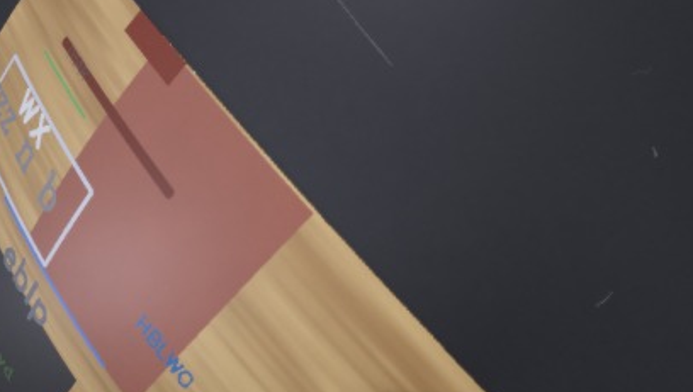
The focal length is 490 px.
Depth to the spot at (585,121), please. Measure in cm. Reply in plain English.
Seen from the camera, the spot at (585,121) lies at a depth of 11.2 centimetres.
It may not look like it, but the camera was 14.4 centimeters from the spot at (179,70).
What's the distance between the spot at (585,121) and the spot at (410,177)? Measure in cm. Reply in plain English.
The distance from the spot at (585,121) to the spot at (410,177) is 4.7 centimetres.
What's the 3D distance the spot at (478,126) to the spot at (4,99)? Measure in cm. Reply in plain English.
The straight-line distance between the spot at (478,126) and the spot at (4,99) is 18.6 centimetres.
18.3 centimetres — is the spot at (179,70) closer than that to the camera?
yes
